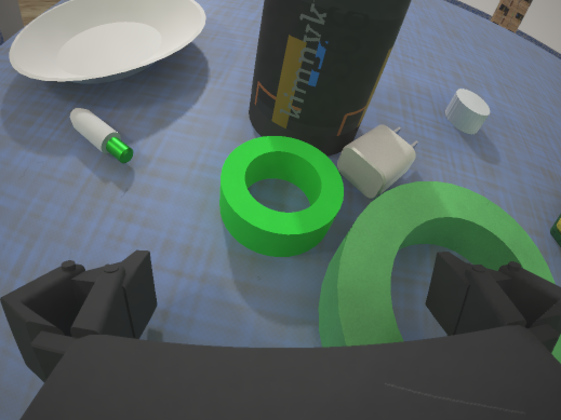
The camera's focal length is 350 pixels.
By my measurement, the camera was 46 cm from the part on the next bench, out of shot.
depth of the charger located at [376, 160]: 15.5 cm
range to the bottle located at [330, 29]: 11.8 cm
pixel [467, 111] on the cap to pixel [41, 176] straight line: 26 cm
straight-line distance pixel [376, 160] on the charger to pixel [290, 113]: 4.6 cm
